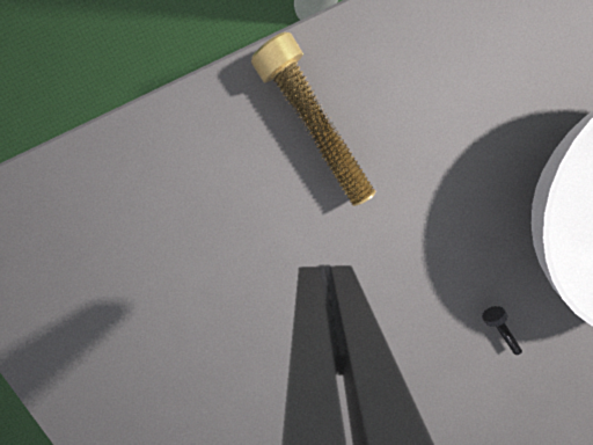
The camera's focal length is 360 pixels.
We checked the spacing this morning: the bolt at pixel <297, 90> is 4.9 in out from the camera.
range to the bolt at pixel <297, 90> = 4.9 in
